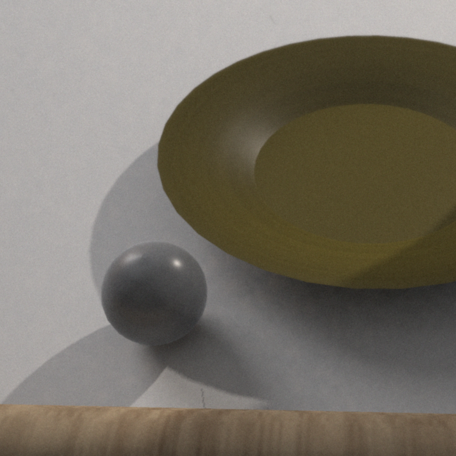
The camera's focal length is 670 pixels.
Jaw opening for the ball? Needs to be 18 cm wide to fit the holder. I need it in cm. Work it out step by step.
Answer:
Distance ≈ 18.8 cm
Opposite edges: (101, 292), (207, 292)
Apparent size = 207 − 101 = 106 px
True size = distance × apparent size ÷ focal length = 18.8 × 106 ÷ 670 = 3.0 cm
